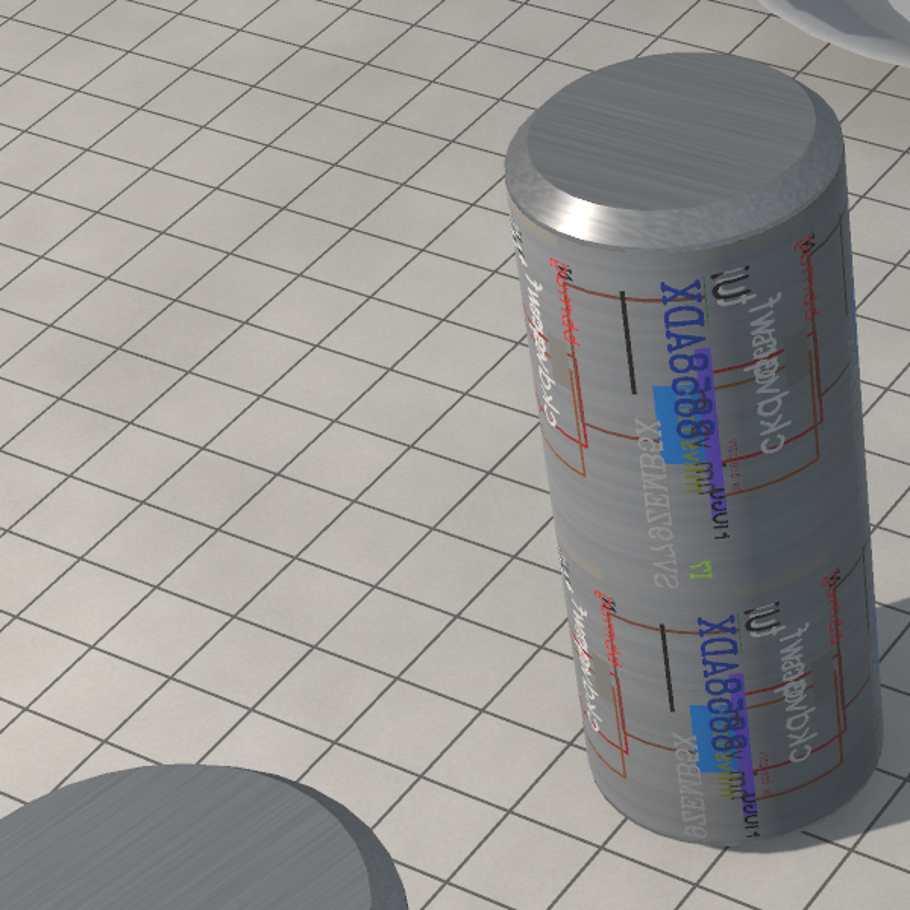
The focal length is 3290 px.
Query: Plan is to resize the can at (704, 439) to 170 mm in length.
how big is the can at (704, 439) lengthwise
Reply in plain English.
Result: It comes to about 138 mm.
